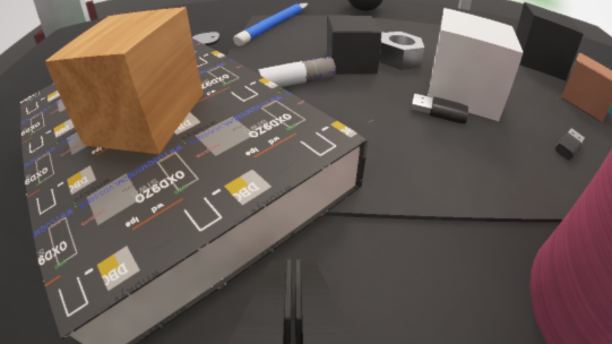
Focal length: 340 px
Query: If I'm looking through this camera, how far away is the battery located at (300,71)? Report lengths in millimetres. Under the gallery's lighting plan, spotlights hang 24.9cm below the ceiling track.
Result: 212 mm
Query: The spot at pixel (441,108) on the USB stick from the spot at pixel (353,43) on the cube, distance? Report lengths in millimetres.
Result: 73 mm
